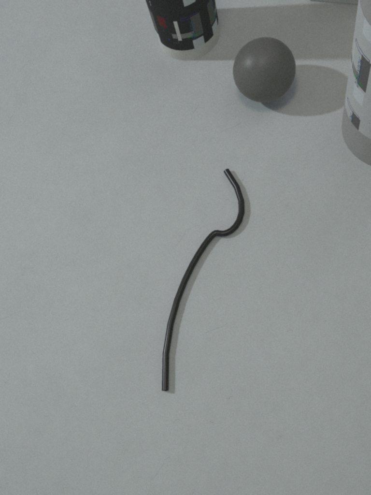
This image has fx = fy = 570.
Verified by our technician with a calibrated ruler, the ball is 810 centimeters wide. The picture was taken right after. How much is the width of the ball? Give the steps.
810 centimeters can't be right, so I'll go by the picture.
Distance from the camera: about 50.3 cm
Opposite edges: (233, 69), (295, 69)
Apparent span = 295 - 233 = 62 px
True span = distance from the camera * apparent span / focal length = 50.3 * 62 / 570 = 5.5 cm
